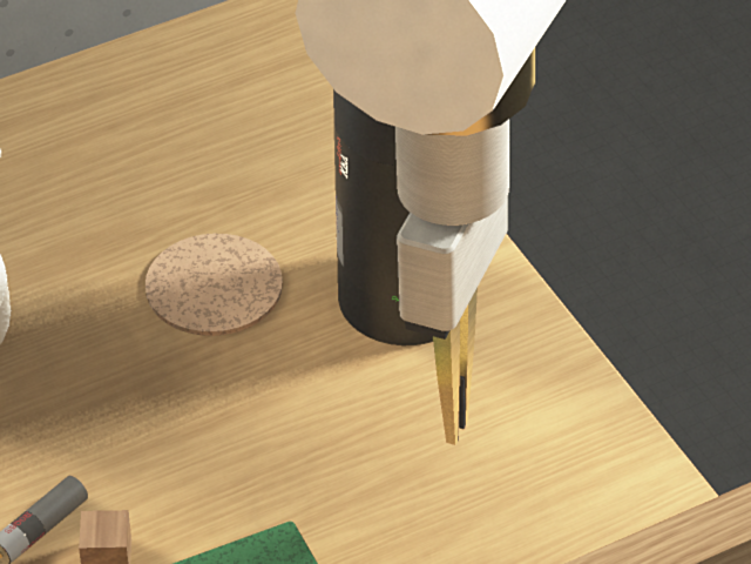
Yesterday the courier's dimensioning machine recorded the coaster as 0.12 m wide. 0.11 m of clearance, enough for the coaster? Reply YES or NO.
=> NO.
